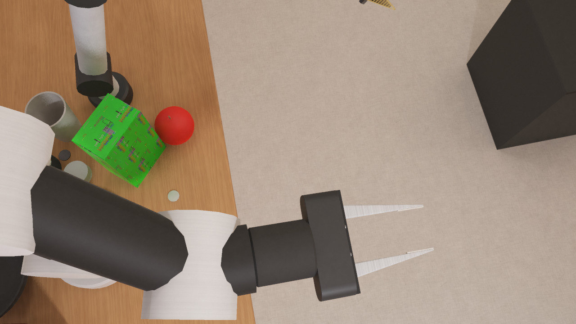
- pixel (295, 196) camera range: 180.2 cm
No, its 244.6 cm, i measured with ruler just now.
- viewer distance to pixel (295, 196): 244.6 cm
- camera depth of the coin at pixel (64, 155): 118.8 cm
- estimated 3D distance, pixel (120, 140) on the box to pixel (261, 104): 167 cm
